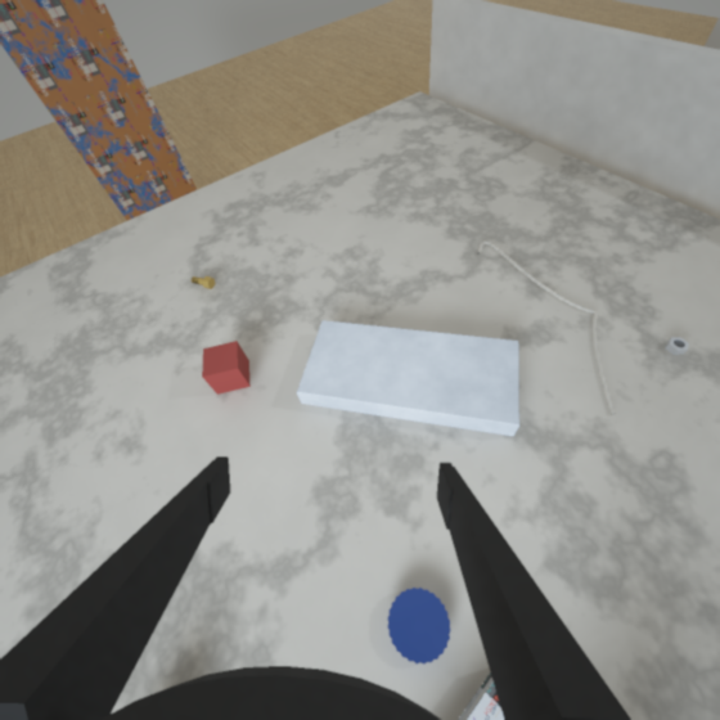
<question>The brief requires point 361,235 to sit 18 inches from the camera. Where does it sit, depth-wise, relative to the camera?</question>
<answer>21.8 inches</answer>
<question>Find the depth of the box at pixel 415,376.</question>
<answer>15 inches</answer>
